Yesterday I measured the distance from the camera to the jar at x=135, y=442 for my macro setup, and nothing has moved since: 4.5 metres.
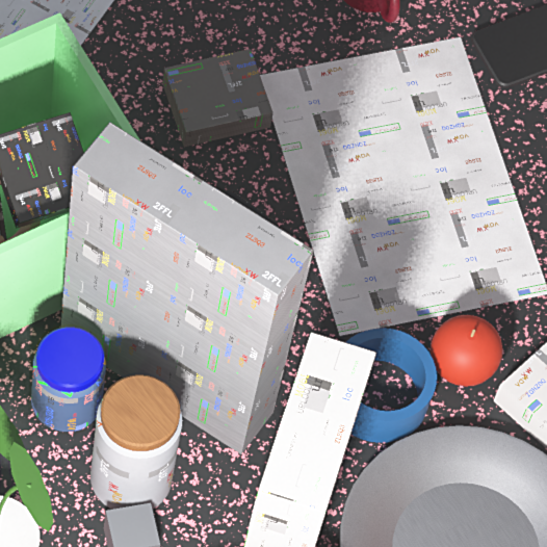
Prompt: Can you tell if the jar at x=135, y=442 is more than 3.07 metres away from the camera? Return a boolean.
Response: True

